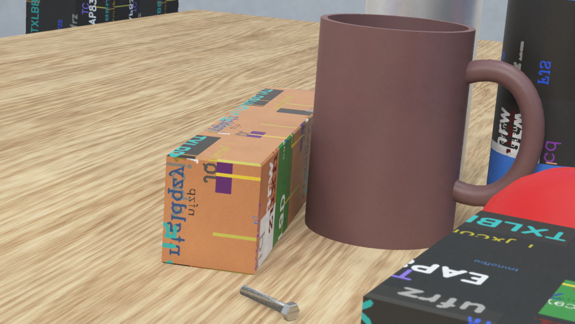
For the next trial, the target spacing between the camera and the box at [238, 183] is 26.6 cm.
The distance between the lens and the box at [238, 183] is 41.7 cm.
